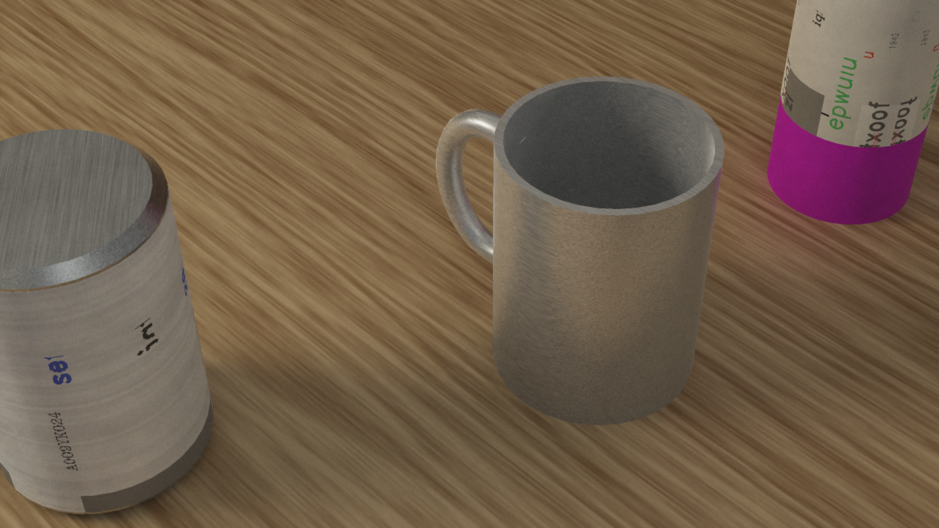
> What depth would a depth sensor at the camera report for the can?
397 mm
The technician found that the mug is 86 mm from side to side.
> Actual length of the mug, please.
129 mm
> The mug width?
86 mm
